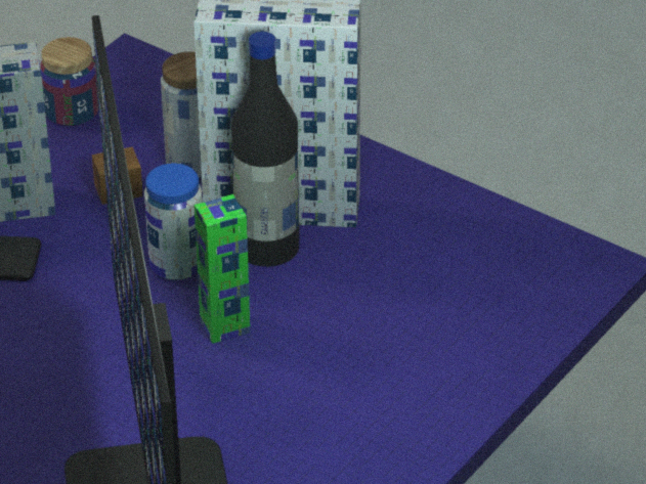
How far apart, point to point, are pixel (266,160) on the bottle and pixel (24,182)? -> 0.33 meters.
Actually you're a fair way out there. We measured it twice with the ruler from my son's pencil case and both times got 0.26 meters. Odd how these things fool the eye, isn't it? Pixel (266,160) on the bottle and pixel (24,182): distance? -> 0.26 meters.
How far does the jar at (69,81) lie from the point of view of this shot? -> 2.33 meters.
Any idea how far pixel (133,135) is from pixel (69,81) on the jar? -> 0.09 meters.
